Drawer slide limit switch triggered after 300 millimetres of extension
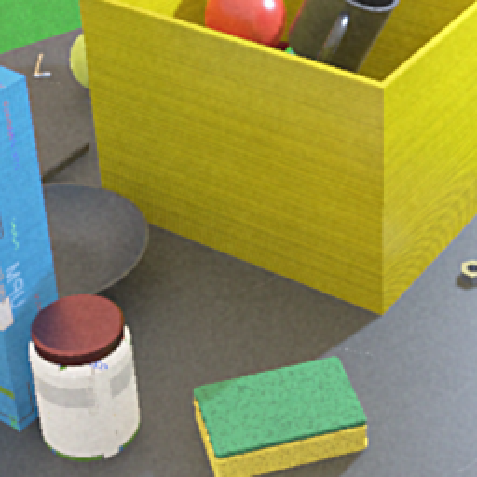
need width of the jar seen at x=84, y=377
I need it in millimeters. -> 69
